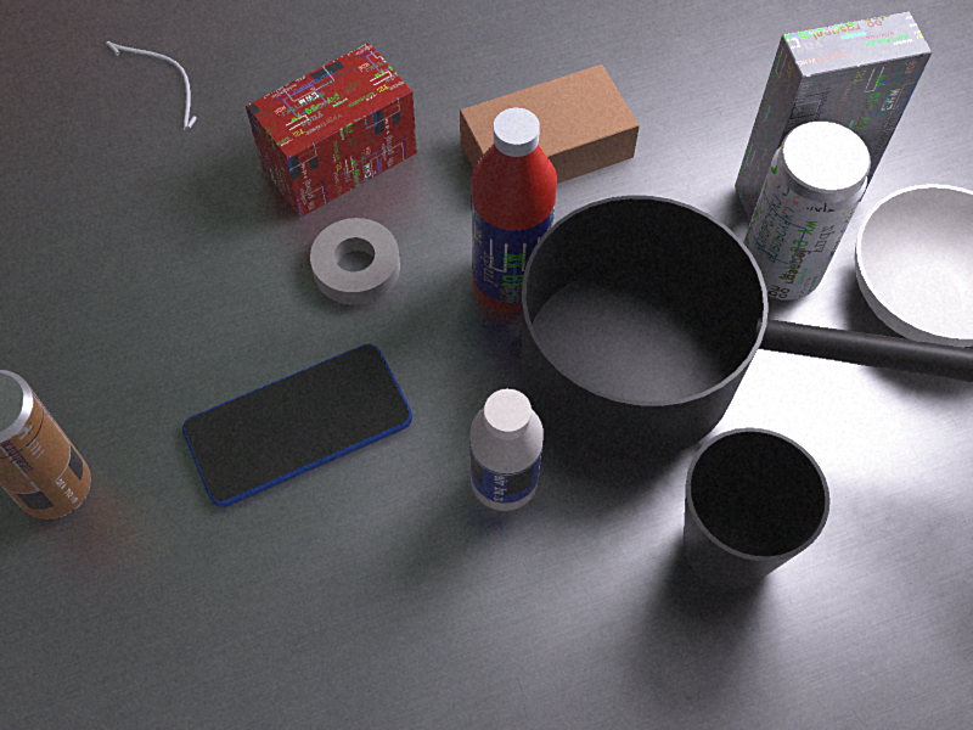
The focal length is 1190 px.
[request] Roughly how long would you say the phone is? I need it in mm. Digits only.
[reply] 157
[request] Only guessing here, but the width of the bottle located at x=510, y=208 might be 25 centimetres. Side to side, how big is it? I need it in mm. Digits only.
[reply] 57
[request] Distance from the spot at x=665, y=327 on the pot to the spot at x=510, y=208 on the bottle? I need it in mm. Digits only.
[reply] 180
